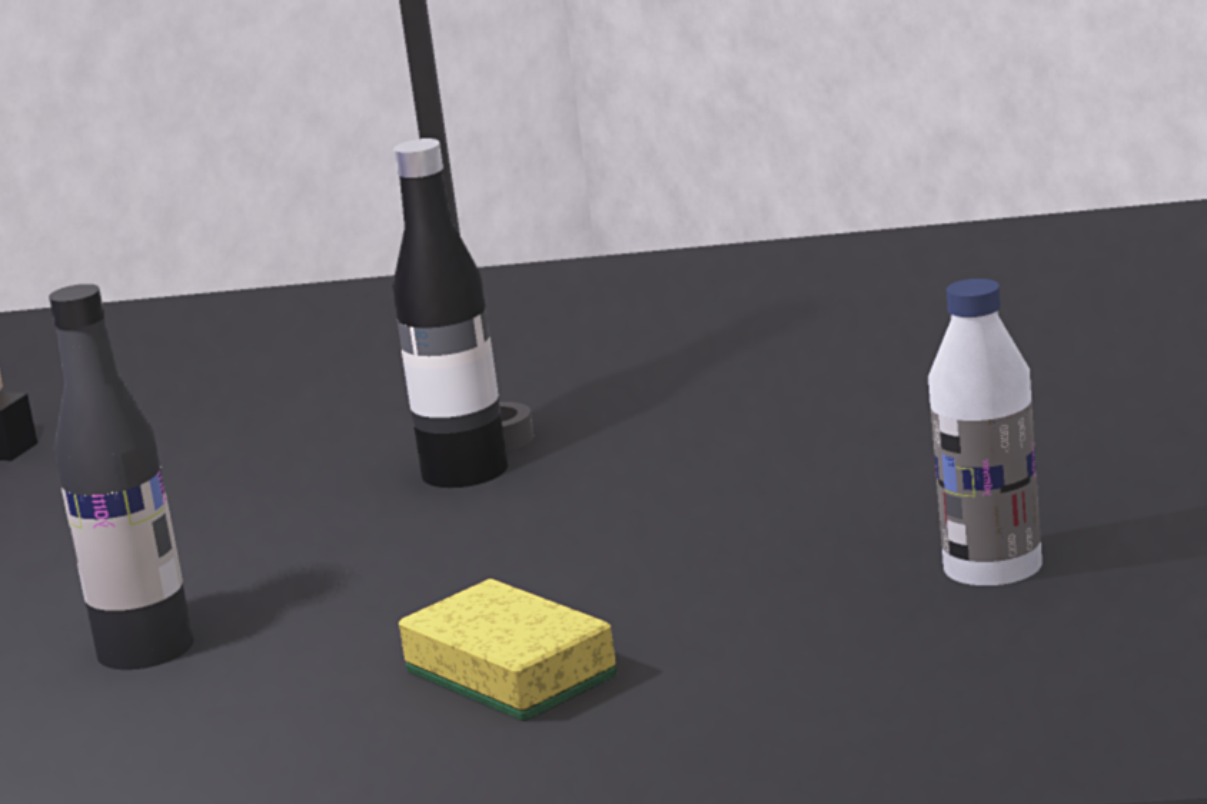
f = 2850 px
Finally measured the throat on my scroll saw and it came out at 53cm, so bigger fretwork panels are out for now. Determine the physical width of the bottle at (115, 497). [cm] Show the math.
Distance from the camera: about 168.9 cm
Opposite edges: (62, 486), (159, 466)
Apparent span = sqrt((159 - 62)^2 + (486 - 466)^2) = 99 px
Real span = distance from the camera * apparent span / focal length = 168.9 * 99 / 2850 = 5.9 cm
